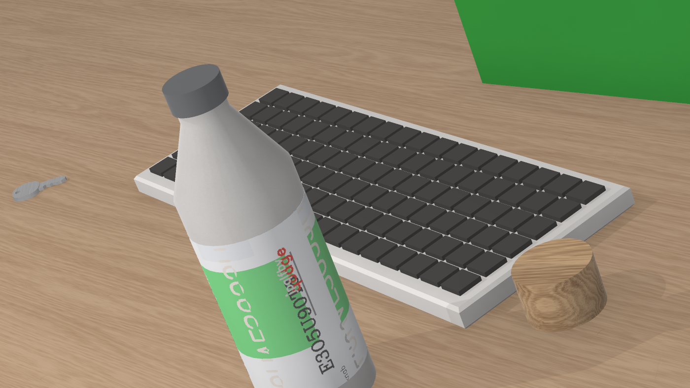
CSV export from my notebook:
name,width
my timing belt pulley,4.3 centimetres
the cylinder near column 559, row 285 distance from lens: 99.9 centimetres
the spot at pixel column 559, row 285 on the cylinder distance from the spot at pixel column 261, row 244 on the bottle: 15.5 centimetres
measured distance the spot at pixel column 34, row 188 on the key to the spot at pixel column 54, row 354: 24 centimetres
